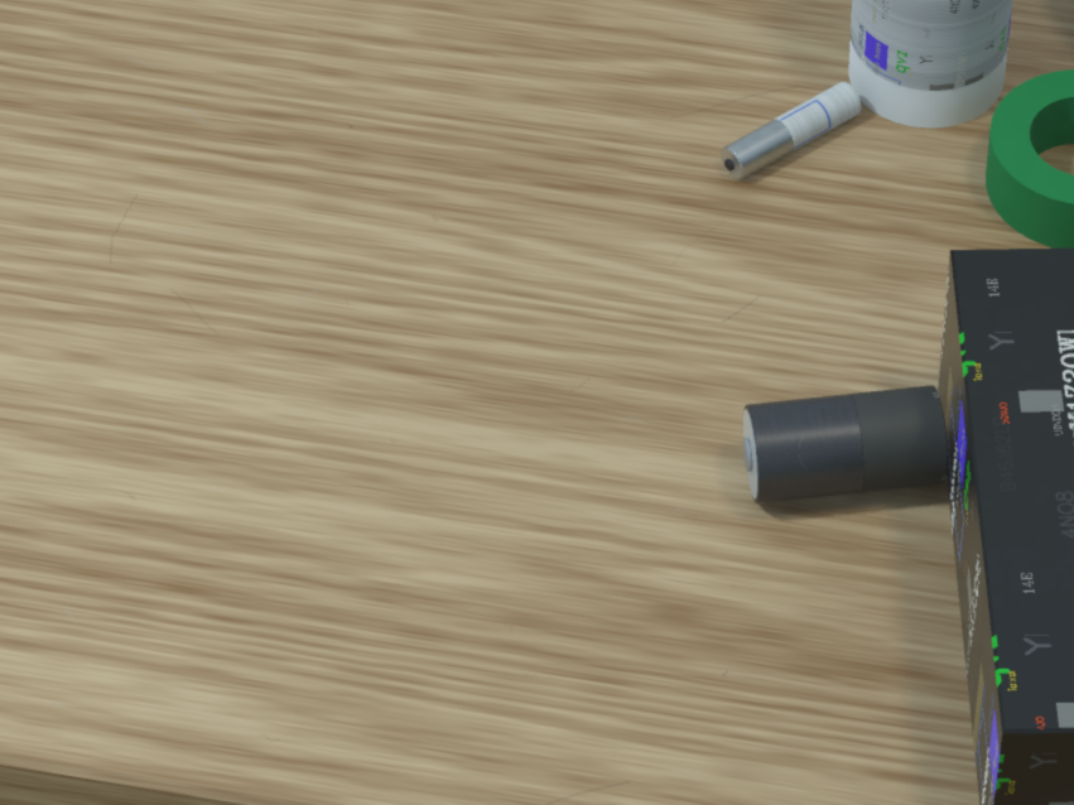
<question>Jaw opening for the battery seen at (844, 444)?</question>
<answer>Roughly 2.5 centimeters.</answer>
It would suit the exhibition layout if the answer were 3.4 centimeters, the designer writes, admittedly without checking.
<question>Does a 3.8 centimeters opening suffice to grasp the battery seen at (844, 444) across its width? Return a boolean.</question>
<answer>True</answer>
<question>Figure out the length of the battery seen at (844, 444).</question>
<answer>Roughly 5.2 centimeters.</answer>
